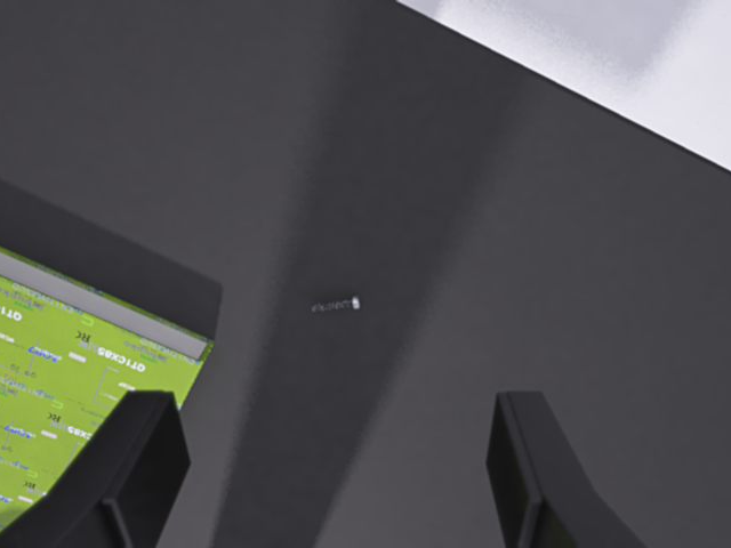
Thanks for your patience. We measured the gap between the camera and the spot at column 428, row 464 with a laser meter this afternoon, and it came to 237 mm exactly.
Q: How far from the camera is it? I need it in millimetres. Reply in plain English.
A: The distance between the lens and the spot at column 428, row 464 is 237 mm.
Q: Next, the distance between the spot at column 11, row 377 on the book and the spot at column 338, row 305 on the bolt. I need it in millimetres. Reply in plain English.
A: Straight-line distance, the spot at column 11, row 377 on the book to the spot at column 338, row 305 on the bolt: 134 mm.
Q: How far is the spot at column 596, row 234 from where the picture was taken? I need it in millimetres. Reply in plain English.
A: Seen from the camera, the spot at column 596, row 234 lies at a depth of 179 mm.
